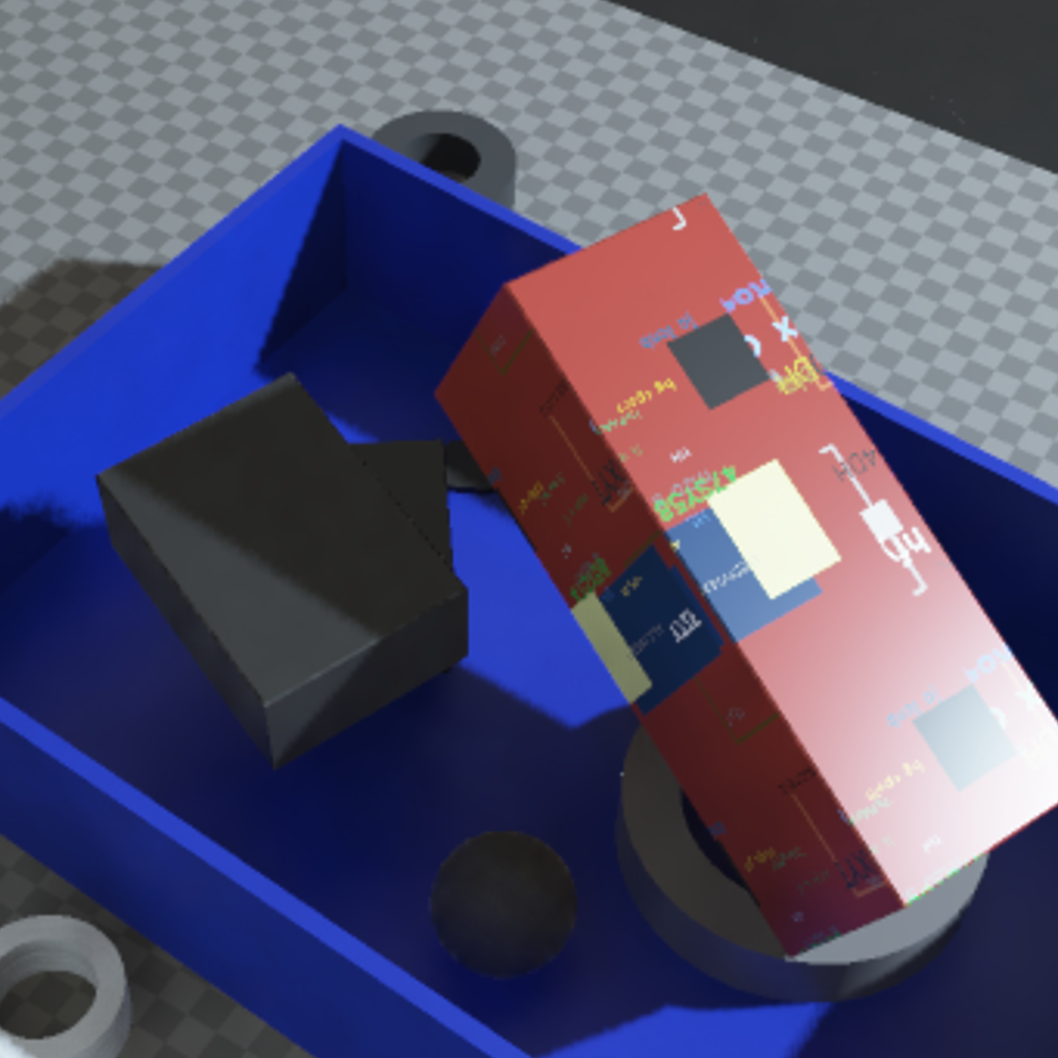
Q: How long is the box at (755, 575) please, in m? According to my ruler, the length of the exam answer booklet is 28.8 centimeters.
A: ~0.194 m.
